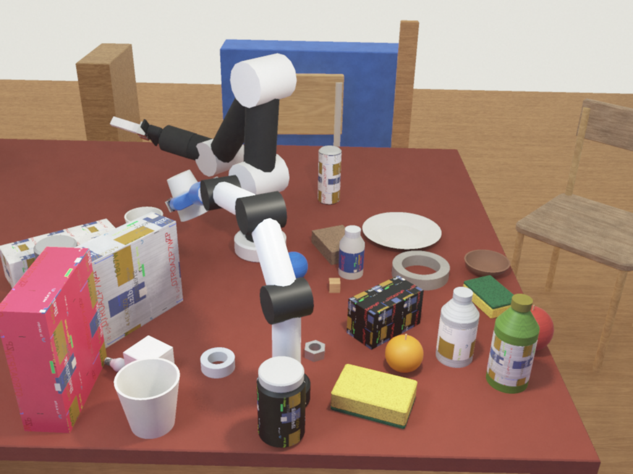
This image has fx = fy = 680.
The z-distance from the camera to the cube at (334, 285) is 128.3cm.
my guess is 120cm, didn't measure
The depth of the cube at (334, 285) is 128.3cm.
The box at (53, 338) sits 89cm from the camera.
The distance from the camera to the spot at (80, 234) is 133.4cm.
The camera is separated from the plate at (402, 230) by 151.2cm.
